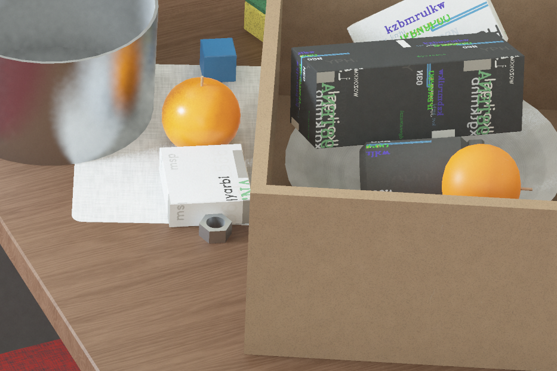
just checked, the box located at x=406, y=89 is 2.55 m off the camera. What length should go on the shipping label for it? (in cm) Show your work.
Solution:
Distance = 255.0 cm (as stated)
Endpoints: (290, 99), (523, 81)
Size in pixels = √((523 - 290)² + (99 - 81)²) = 234 px
Focal length ≈ 3300 px
Physical size = distance · size in pixels / focal length = 255.0 · 234 / 3300 = 18.1 cm
